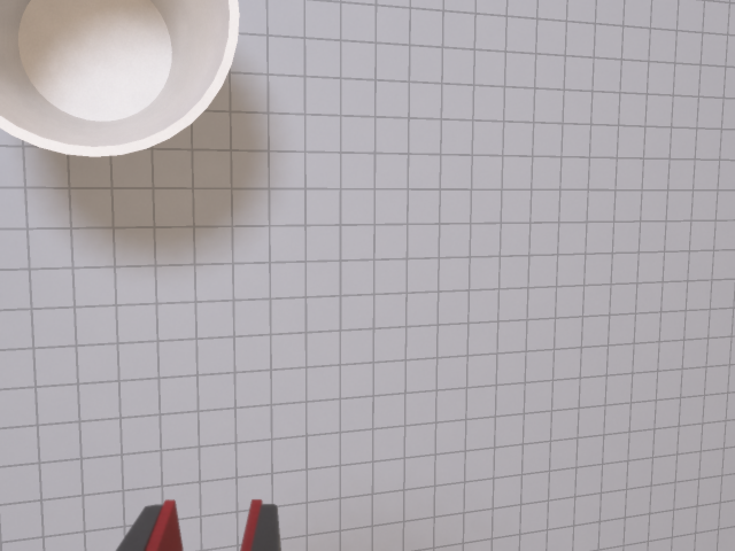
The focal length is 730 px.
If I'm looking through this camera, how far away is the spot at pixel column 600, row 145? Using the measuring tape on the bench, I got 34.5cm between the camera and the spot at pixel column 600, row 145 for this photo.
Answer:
34.5cm.
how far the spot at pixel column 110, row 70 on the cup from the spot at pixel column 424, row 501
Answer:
About 22.7cm.
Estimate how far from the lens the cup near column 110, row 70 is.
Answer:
About 27.2cm.
